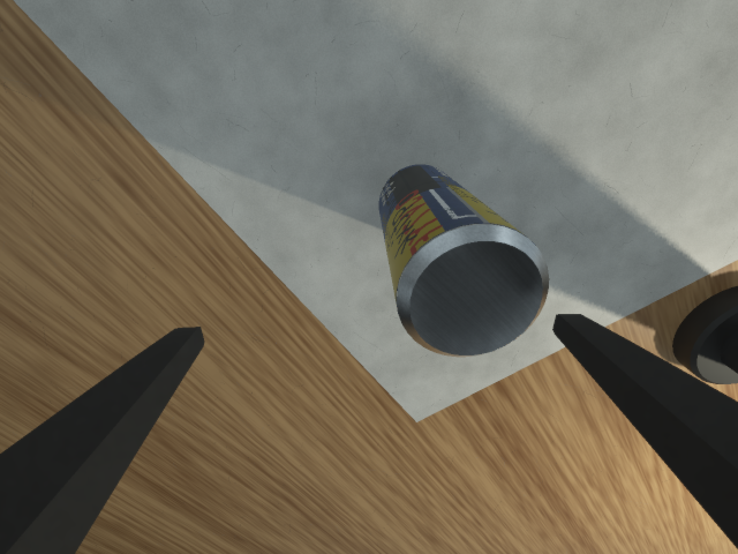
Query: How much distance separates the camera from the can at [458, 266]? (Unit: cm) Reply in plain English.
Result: Around 10.8cm.
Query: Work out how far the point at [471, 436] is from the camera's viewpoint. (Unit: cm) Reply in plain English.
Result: Roughly 34.4cm from the viewpoint.
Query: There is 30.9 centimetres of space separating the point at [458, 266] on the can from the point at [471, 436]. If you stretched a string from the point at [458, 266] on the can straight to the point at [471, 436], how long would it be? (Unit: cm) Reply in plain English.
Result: It comes to 30.9cm.
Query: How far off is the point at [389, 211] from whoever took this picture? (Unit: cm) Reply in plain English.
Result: 18.1cm from the camera.
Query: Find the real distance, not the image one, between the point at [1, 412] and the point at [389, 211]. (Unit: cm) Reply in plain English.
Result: I get 42.5cm.
